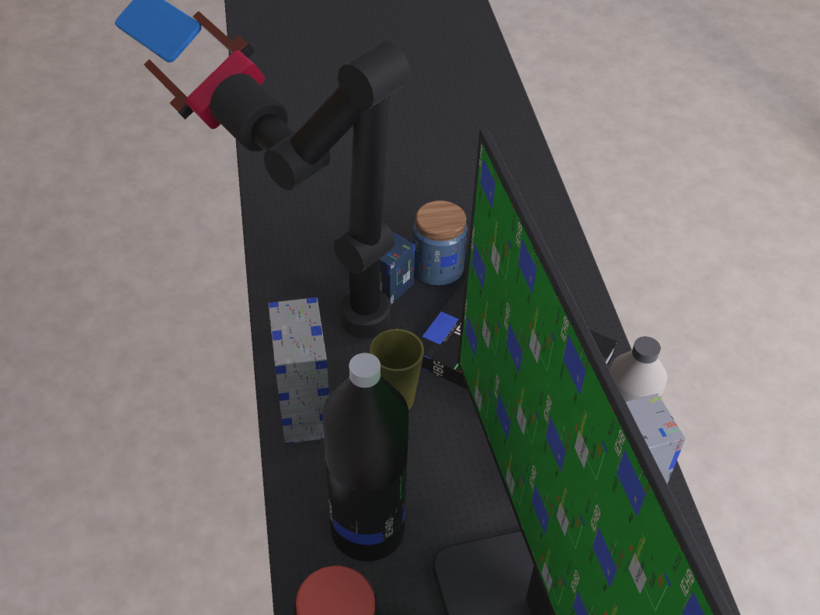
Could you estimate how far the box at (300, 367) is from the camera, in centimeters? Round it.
The range from the camera to the box at (300, 367) is 115 cm.
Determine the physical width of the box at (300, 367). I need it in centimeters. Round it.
The box at (300, 367) has a width of 6 cm.
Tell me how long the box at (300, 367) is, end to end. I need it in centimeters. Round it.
The true length of the box at (300, 367), not its pixel size, is 19 cm.
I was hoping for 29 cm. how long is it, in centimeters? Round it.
Along its longest axis, the box at (300, 367) measures 19 cm.
